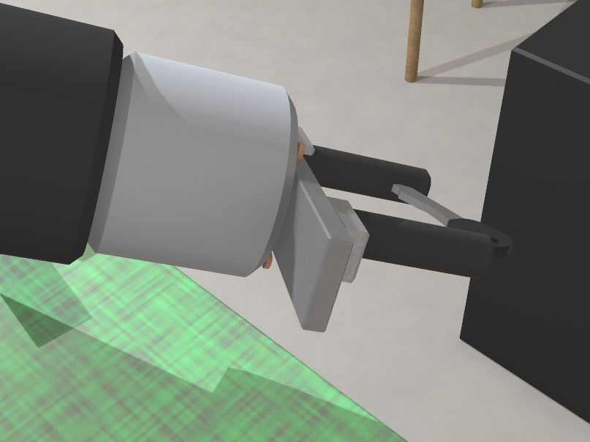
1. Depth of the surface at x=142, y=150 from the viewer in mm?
209 millimetres
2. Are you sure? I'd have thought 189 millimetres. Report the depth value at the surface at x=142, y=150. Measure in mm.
209 millimetres
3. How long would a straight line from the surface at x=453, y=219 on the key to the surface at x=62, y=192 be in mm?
116 millimetres
